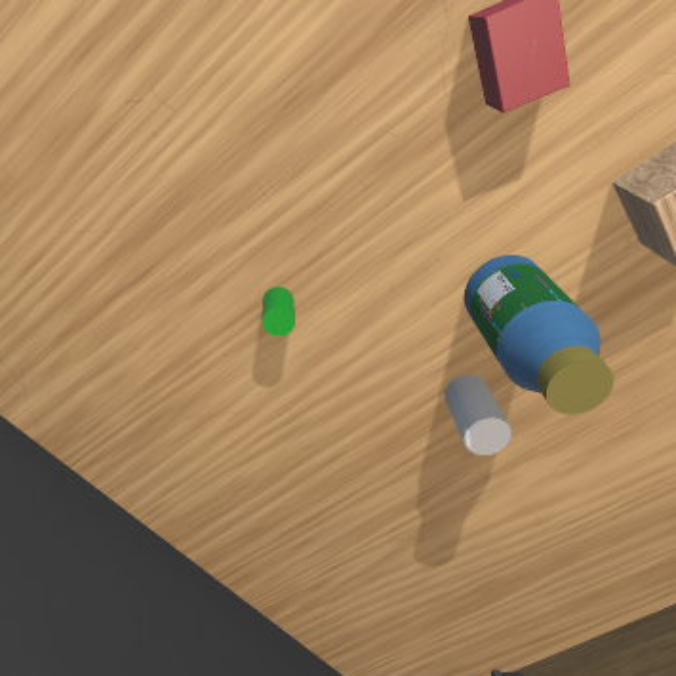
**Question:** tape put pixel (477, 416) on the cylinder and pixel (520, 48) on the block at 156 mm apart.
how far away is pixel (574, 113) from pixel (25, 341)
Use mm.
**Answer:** Roughly 277 mm

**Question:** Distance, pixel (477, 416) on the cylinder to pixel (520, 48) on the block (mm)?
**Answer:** 156 mm

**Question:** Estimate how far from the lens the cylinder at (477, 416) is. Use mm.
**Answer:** Roughly 302 mm

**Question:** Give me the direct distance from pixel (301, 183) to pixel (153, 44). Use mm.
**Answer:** Roughly 82 mm

